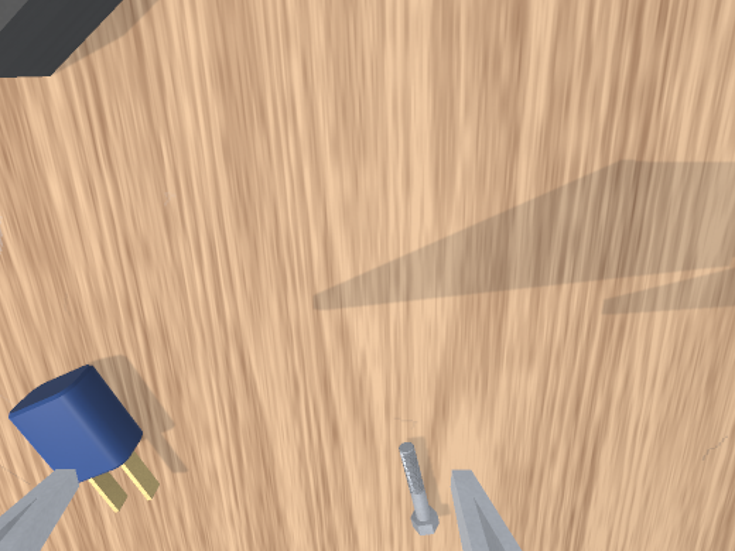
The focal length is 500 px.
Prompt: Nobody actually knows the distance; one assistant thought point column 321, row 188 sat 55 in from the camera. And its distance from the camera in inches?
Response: approx. 5.2 in

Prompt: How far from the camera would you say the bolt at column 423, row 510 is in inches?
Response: approx. 6.5 in

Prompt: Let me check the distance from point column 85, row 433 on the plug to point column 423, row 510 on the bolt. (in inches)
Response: approx. 4.2 in

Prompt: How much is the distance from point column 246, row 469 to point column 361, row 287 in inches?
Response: approx. 3 in

